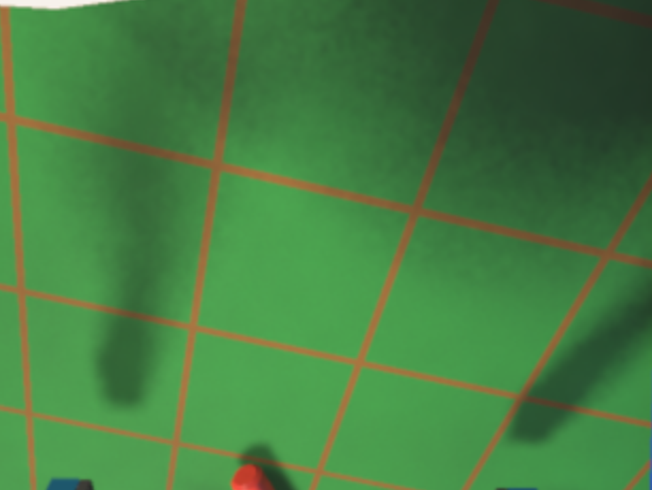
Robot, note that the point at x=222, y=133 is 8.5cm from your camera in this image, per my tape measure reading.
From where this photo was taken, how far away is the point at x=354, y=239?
The camera is 9.3cm from the point at x=354, y=239.

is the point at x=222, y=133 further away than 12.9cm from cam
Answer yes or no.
No

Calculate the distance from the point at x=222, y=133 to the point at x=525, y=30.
4.4cm

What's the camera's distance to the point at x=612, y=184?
The camera is 8.9cm from the point at x=612, y=184.

